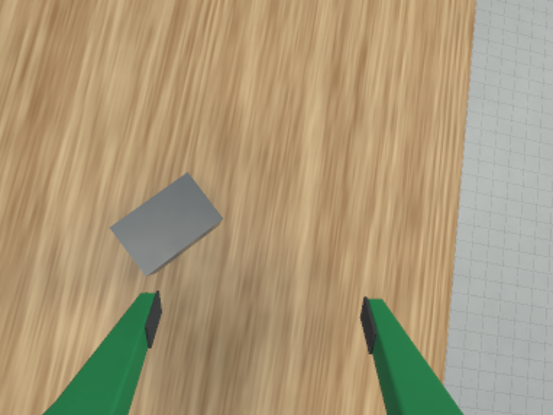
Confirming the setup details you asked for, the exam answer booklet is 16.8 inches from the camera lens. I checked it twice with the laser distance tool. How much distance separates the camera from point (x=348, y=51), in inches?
About 15.4 inches
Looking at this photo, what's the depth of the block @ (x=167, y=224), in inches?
About 11.1 inches
